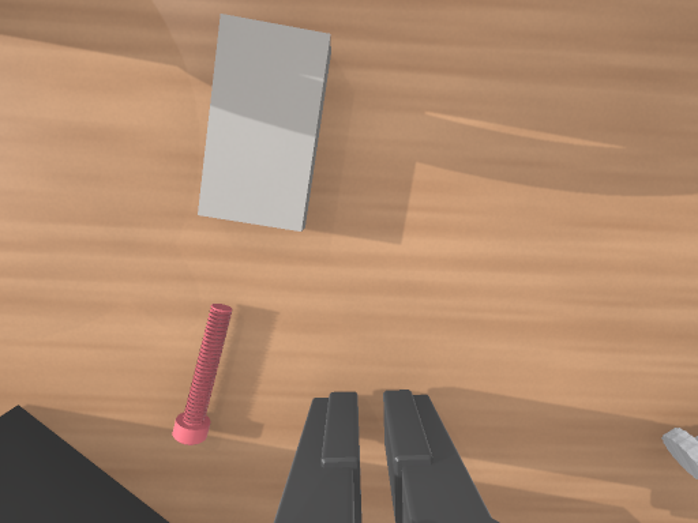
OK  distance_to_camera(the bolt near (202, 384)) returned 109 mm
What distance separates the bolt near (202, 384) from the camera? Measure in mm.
109 mm
